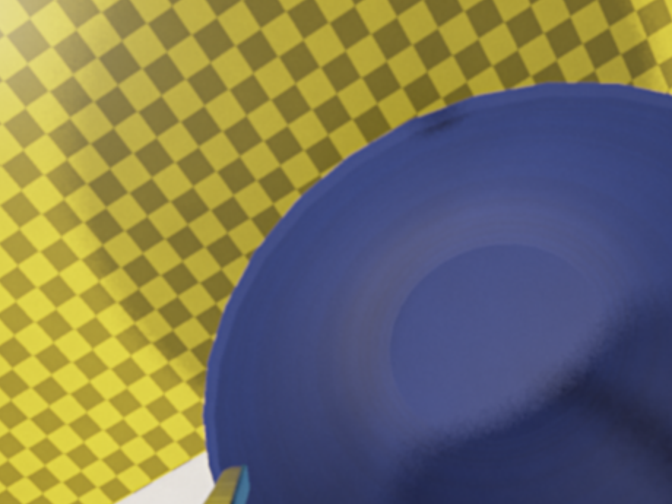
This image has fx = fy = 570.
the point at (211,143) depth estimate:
18.6 centimeters
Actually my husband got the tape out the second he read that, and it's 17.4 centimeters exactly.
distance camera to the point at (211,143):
17.4 centimeters
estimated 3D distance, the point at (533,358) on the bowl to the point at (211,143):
12.6 centimeters
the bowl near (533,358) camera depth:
19 centimeters
